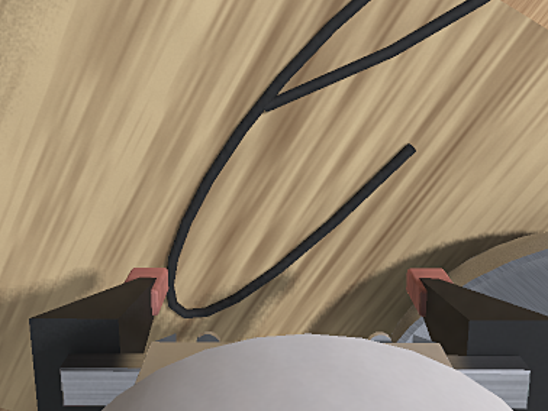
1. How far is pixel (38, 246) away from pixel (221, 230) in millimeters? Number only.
73
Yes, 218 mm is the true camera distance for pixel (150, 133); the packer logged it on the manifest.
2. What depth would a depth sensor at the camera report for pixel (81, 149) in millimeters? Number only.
220
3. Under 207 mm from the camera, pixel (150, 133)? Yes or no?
No.
